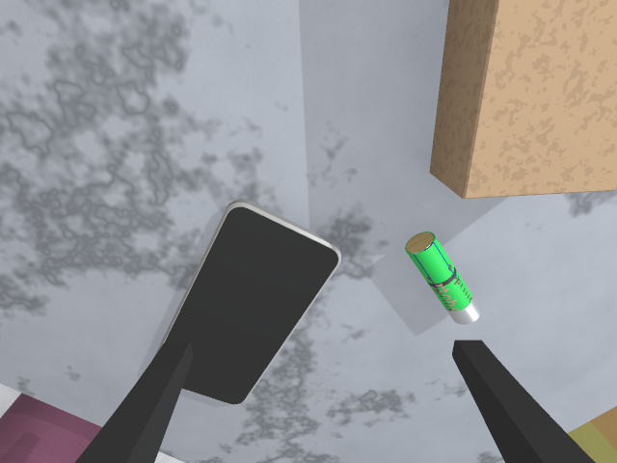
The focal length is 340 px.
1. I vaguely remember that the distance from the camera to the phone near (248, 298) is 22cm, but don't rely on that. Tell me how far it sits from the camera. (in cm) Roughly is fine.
Approx. 21cm
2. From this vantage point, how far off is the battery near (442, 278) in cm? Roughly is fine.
Approx. 19cm
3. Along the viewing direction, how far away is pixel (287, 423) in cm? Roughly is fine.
Approx. 27cm
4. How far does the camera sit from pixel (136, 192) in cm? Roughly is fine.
Approx. 18cm
